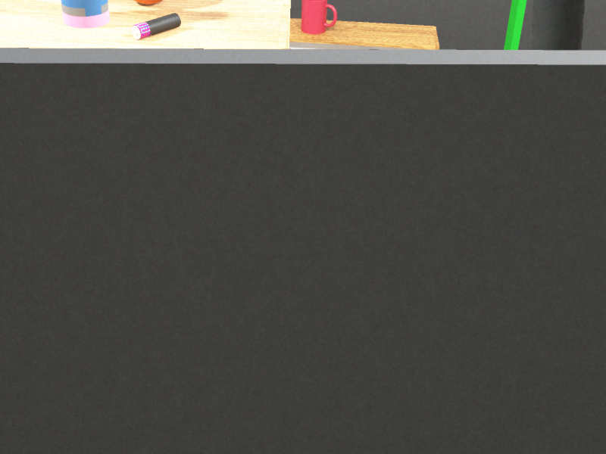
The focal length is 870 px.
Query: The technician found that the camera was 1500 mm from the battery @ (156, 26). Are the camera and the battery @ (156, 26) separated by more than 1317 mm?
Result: yep
